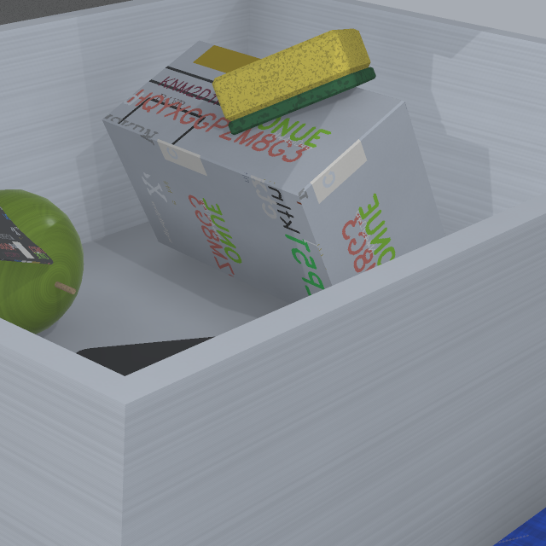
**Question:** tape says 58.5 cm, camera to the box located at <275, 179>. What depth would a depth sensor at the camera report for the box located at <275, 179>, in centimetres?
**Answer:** 58.5 cm

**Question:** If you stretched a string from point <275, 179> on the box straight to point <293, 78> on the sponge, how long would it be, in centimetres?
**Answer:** 5 cm

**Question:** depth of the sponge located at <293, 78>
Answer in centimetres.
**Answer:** 60.6 cm

